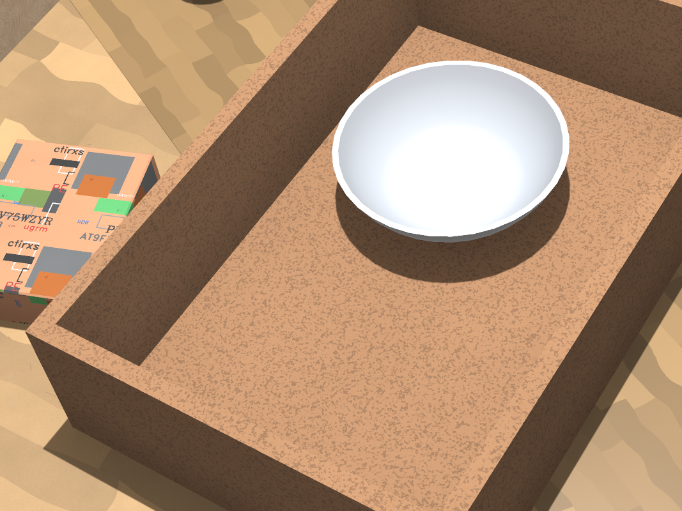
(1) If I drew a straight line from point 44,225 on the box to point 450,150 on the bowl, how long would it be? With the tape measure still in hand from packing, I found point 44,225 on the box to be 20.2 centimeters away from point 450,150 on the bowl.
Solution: 20.2 centimeters.
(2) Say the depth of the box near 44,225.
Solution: 70.5 centimeters.
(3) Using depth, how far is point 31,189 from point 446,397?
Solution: 23.2 centimeters.
